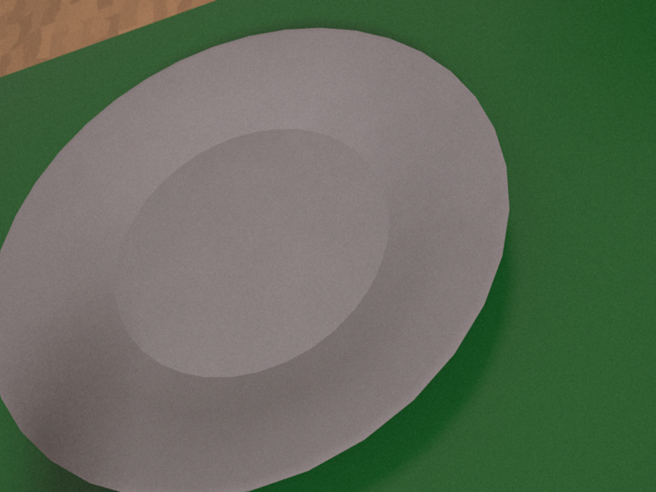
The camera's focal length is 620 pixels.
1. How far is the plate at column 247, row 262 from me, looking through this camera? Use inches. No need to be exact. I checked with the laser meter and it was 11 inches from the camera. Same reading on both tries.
11 inches.
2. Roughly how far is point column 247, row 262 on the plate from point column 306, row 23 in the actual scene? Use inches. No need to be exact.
7 inches.
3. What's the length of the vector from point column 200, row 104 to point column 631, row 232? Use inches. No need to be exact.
9 inches.
